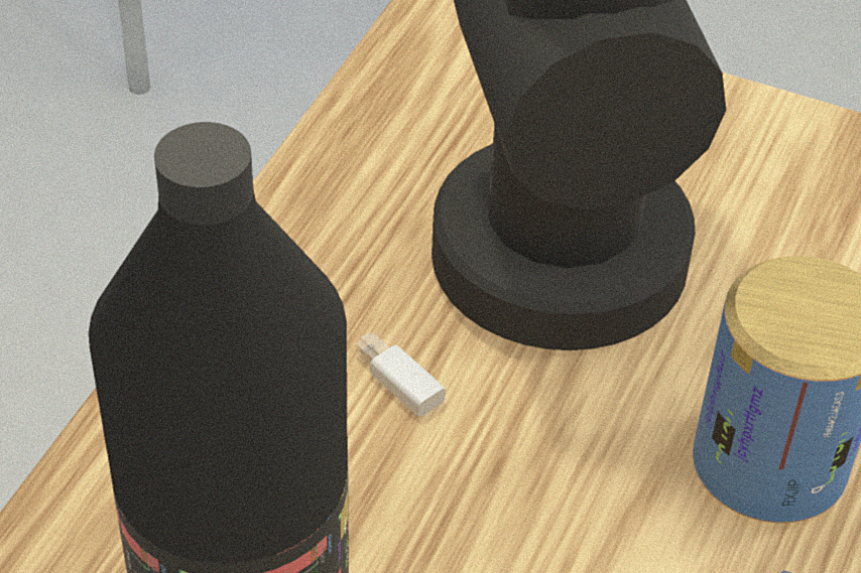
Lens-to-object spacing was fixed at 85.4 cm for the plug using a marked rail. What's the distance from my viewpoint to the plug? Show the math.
Depth ≈ 85.4 cm (your figure)
There's nothing to calculate: the depth is 85.4 cm.
